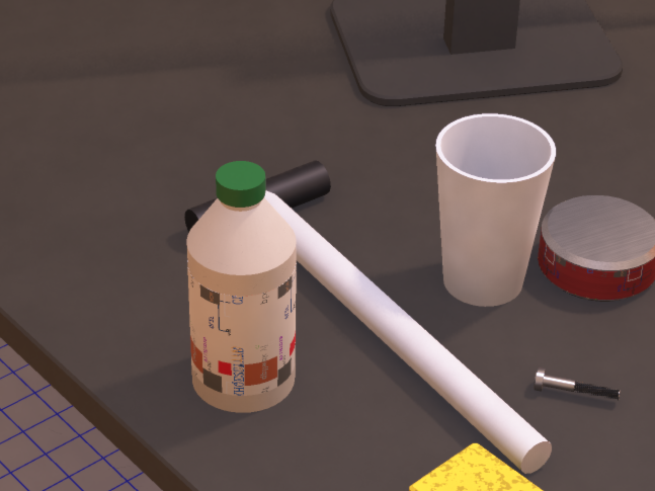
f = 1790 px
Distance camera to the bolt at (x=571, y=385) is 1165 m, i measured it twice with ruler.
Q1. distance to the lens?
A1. That 1165 m doesn't fit this picture. I'd estimate 1165 millimetres.

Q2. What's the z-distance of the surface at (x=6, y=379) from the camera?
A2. Around 2082 millimetres.

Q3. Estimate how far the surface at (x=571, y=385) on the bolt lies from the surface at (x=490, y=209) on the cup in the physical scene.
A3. I'd say 126 millimetres.

